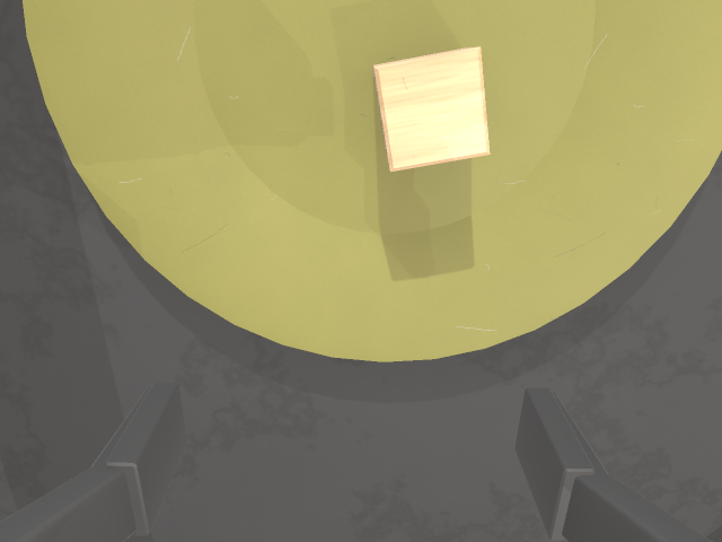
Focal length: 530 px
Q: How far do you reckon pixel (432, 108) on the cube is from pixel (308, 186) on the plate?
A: 56 millimeters
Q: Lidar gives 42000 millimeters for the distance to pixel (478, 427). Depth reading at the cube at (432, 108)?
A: 147 millimeters
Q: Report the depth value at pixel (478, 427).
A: 42000 millimeters can't be right. It looks like about 227 millimeters.
